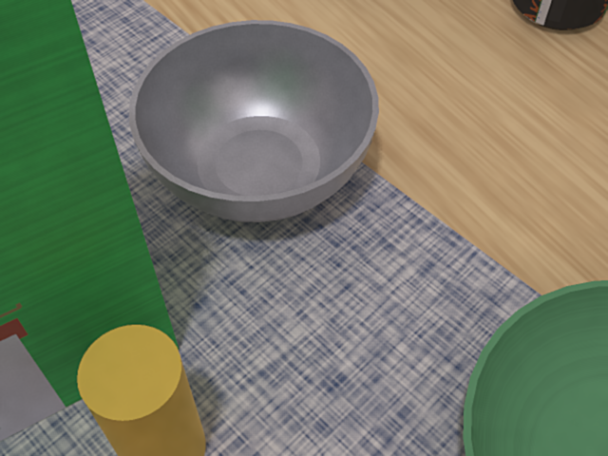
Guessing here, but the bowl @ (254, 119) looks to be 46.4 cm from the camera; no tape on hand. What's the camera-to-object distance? 41.5 cm
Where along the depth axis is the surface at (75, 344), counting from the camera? 29.3 cm
